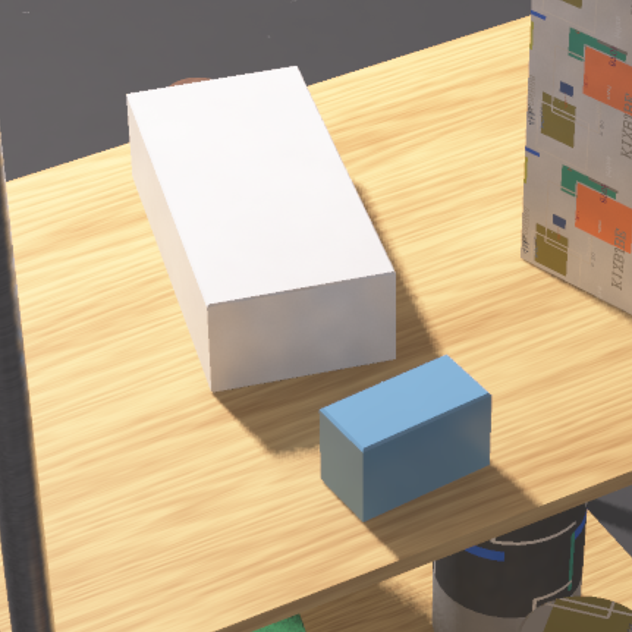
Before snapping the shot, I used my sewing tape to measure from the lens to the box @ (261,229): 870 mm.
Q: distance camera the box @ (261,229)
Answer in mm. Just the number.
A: 870
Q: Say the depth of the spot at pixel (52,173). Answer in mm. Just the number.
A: 960
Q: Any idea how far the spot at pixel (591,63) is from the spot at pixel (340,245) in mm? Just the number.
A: 99
